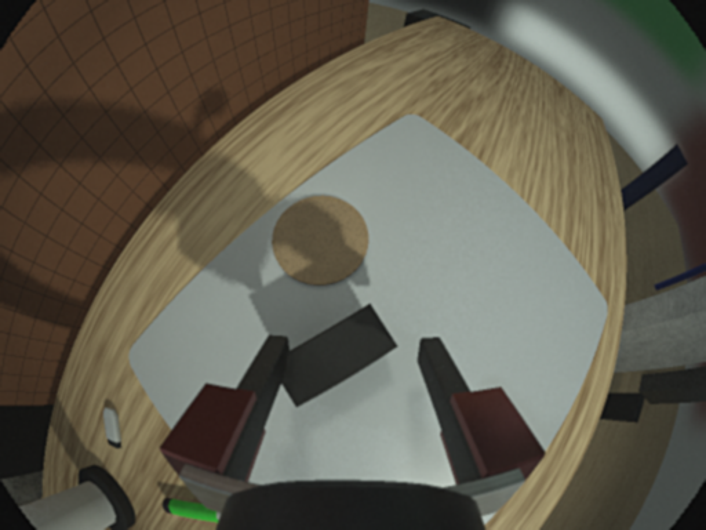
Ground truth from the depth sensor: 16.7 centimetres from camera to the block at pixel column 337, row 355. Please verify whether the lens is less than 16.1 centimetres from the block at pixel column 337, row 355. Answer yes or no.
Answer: No
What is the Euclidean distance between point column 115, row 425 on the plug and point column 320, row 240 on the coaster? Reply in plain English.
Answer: Straight line: 33 centimetres.
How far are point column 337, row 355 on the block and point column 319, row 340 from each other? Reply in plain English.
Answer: 1.6 centimetres
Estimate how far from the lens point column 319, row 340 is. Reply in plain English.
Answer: 17 centimetres from the camera.
